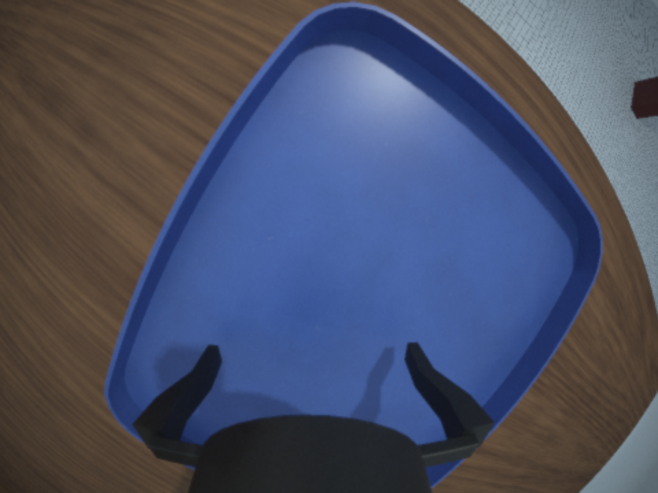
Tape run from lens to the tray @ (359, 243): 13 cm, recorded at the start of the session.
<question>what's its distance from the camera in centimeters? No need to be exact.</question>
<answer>13 cm.</answer>
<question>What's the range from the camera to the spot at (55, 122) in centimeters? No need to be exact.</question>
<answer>The depth is 11 cm.</answer>
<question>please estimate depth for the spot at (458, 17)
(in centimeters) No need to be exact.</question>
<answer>That's 12 cm.</answer>
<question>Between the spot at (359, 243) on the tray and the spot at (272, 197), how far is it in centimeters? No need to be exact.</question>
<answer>4 cm</answer>
